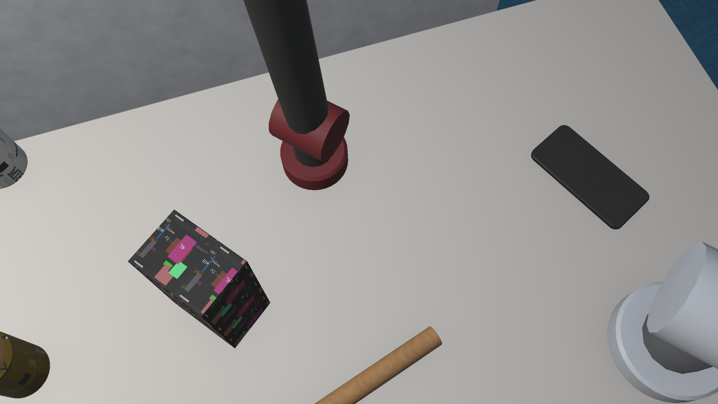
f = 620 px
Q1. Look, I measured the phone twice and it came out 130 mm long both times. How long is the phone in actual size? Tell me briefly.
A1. It's 130 mm long.

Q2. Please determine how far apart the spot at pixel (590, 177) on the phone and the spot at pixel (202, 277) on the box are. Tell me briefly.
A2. It comes to 451 mm.

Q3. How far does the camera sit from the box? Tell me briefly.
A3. It's 526 mm away.

